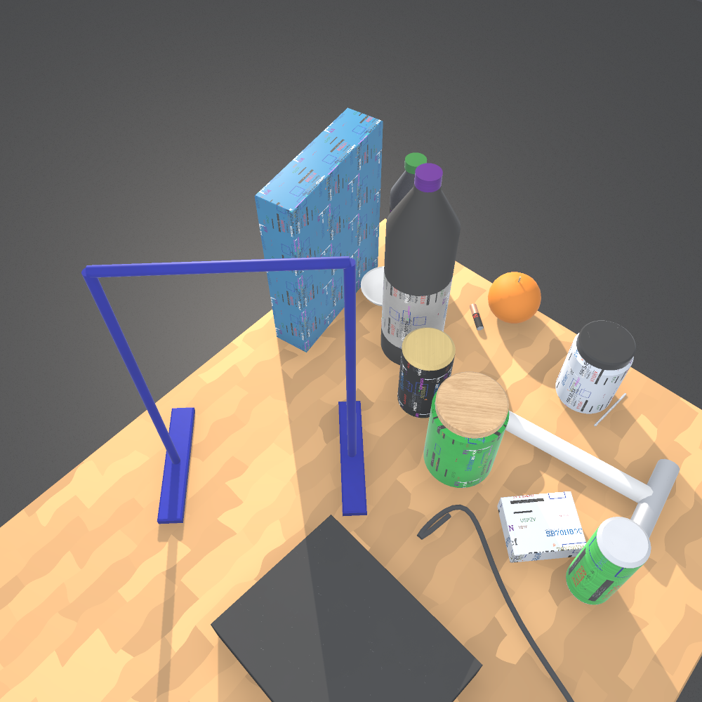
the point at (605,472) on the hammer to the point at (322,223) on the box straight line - 18 in.
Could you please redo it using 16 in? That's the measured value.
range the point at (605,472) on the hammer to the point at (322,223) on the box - 16 in.
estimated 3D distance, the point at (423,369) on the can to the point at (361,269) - 9 in.
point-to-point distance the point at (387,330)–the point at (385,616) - 13 in.
